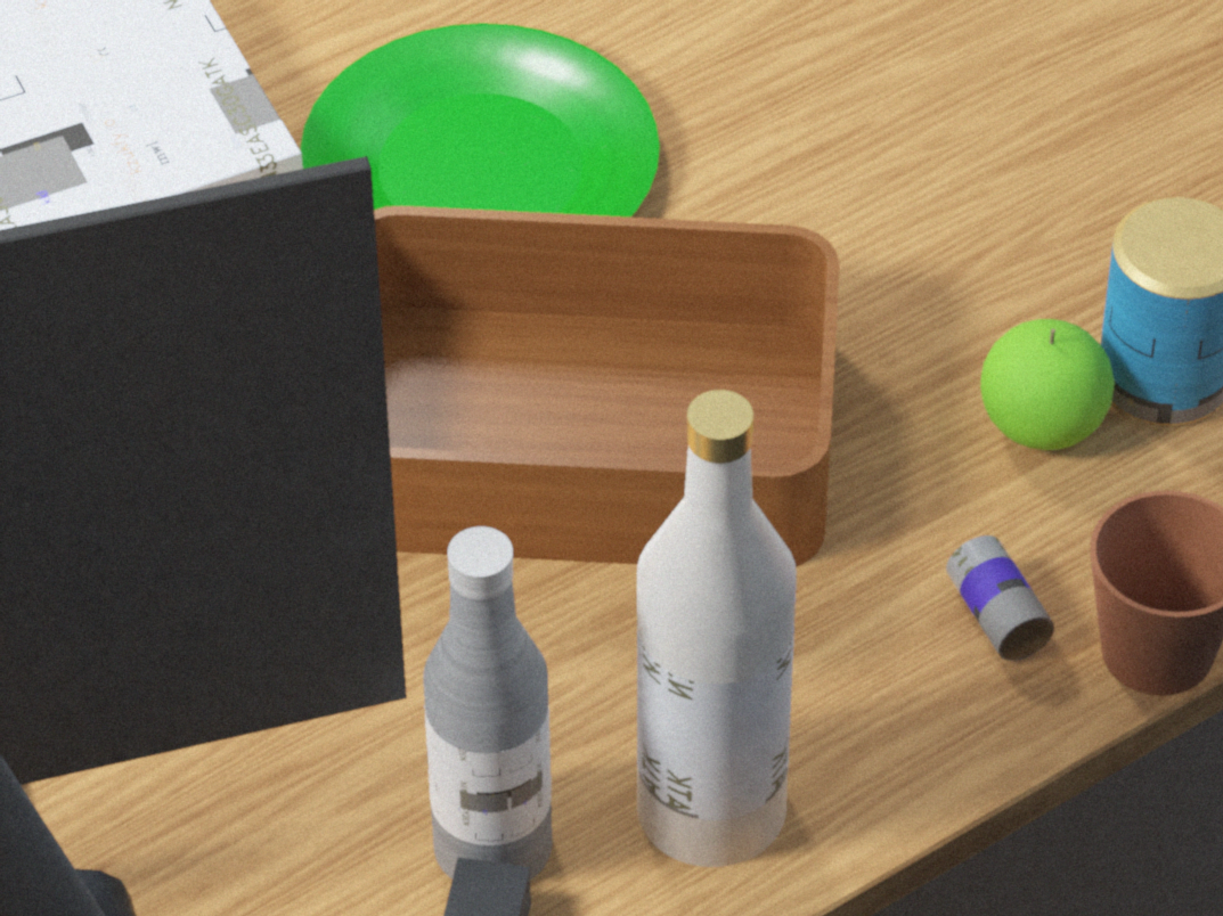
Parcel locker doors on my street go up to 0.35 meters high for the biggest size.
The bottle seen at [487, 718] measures 0.06 meters across.
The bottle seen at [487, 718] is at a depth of 2.07 meters.
